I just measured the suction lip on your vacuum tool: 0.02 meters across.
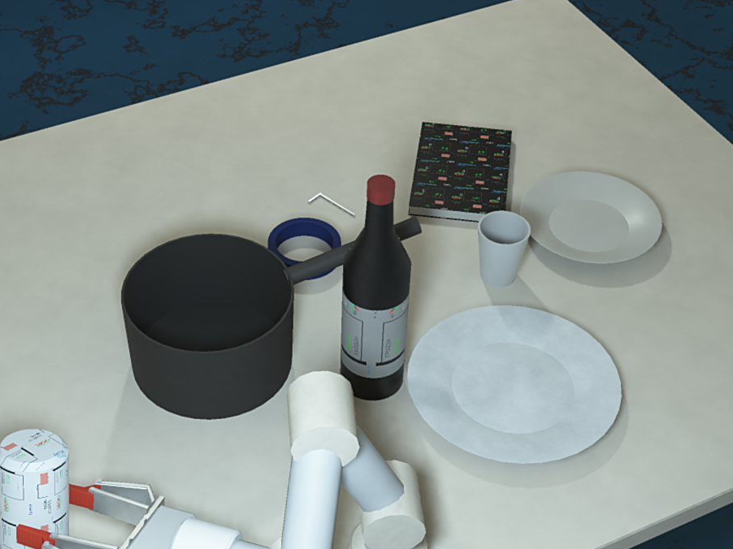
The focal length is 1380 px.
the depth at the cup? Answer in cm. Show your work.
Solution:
Real span ≈ 9.5 cm
Edge pixels: (504, 211), (504, 286)
Apparent span = 286 - 211 = 75 px
Distance from the camera = focal length * real span / apparent span = 1380 * 9.5 / 75 = 174.8 cm
